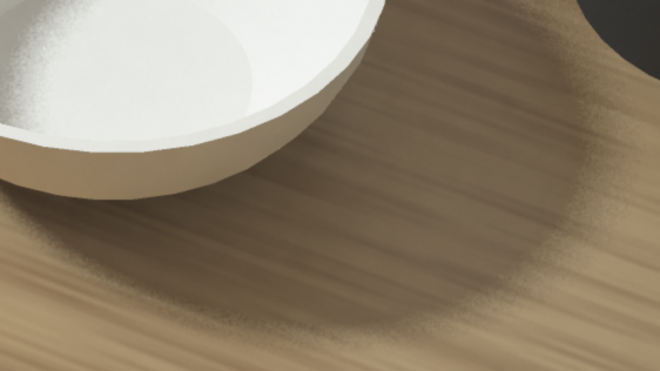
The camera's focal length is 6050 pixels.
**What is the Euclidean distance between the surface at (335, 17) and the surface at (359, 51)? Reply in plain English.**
About 3.1 cm, straight-line.

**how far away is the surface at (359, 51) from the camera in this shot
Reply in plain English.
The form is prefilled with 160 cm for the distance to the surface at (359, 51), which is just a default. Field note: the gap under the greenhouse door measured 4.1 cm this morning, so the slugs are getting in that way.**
112.1 cm, roughly.

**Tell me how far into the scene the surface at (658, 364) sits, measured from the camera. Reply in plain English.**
Approximately 111.6 cm.

